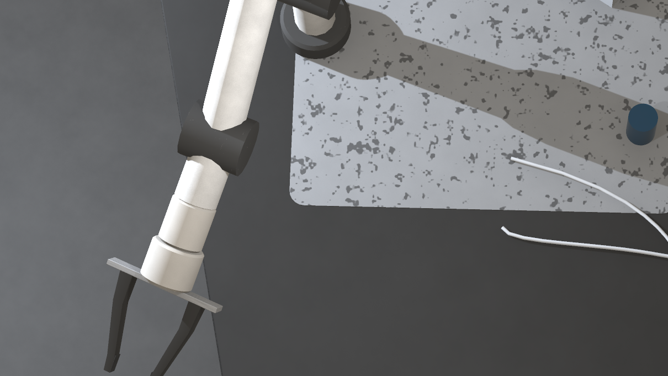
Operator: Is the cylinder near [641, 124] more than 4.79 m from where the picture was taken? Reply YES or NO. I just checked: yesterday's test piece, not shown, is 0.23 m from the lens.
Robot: NO
